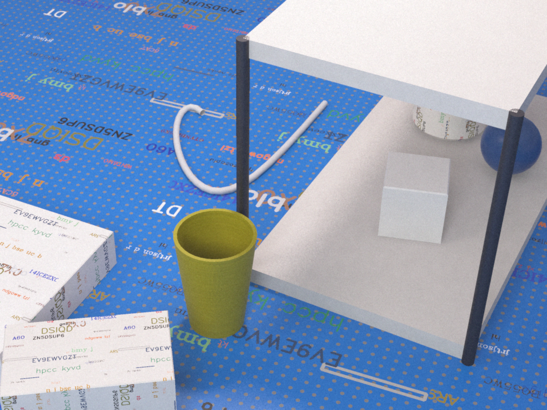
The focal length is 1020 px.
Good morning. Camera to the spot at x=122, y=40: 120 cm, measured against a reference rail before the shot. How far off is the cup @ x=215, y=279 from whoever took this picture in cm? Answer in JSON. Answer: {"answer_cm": 76.7}
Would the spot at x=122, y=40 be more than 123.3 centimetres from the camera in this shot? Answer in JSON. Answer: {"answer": false}
